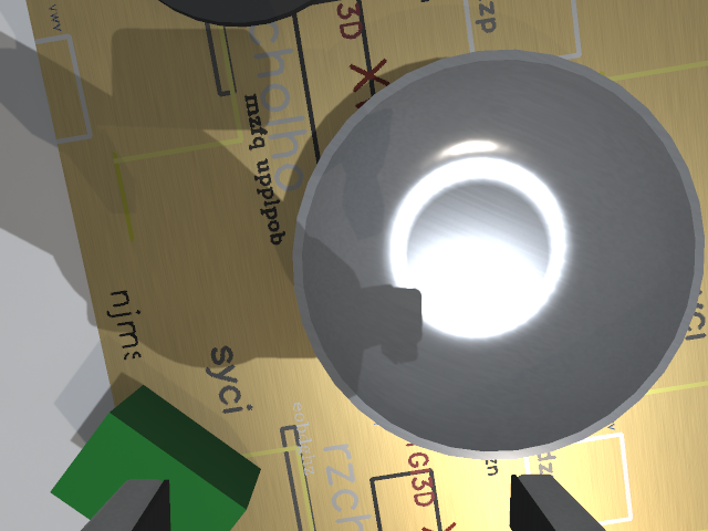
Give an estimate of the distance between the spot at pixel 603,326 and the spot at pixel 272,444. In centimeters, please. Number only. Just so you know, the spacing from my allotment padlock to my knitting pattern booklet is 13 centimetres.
13.2
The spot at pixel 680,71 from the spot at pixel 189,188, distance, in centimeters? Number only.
18.6
